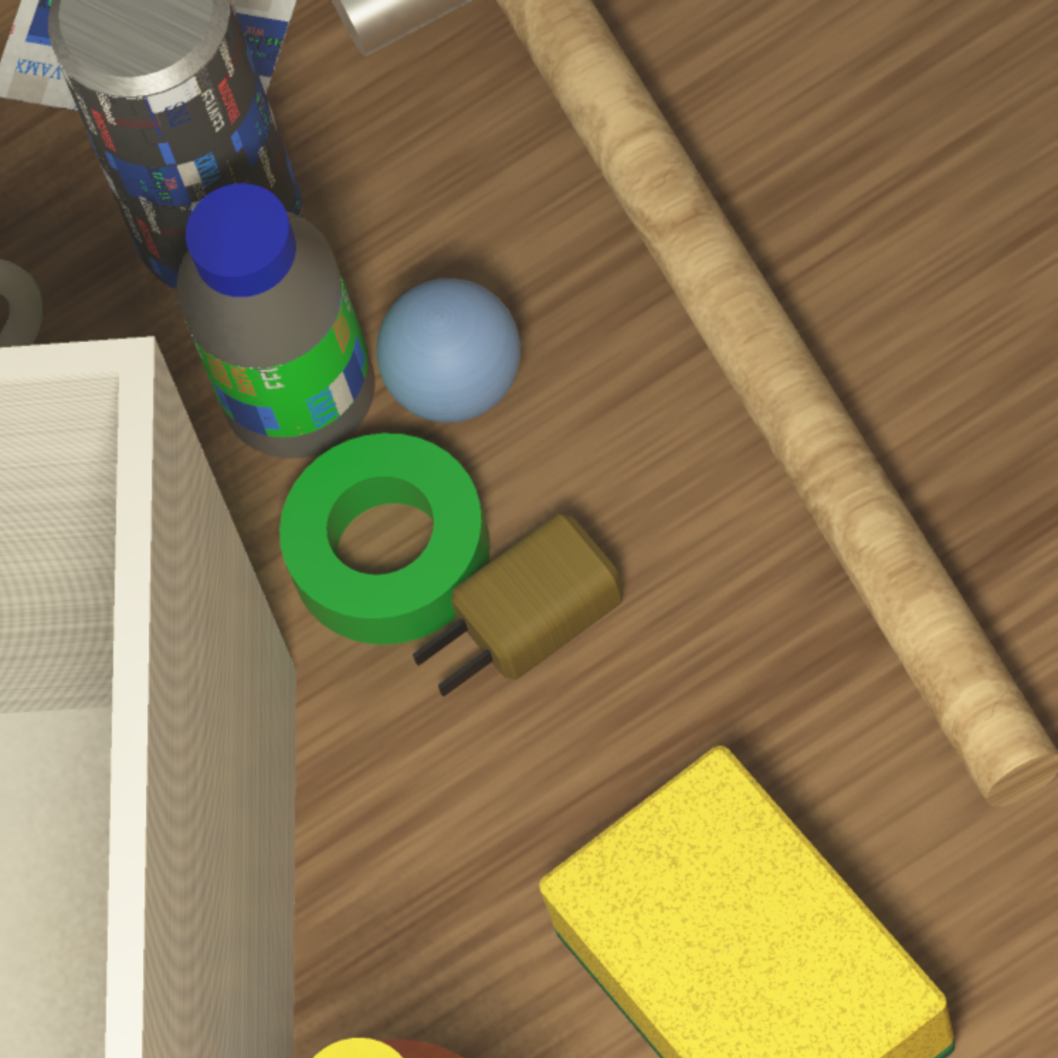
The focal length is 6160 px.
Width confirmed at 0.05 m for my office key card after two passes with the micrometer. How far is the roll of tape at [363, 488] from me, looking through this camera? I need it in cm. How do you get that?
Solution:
Real size ~ 6.0 cm
Endpoints: (288, 571), (482, 506)
Size in the image = sqrt((482 - 288)**2 + (571 - 506)**2) = 205 px
Distance from the camera = focal length * real size / size in the image = 6160 * 6.0 / 205 = 180.3 cm
